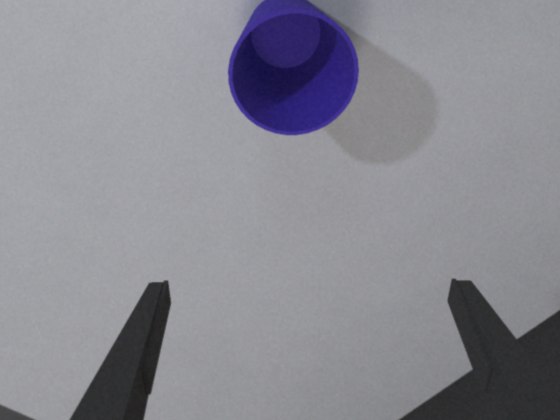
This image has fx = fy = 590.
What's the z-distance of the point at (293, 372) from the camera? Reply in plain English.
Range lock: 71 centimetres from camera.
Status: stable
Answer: Seen from the camera, the point at (293, 372) lies at a depth of 71 centimetres.
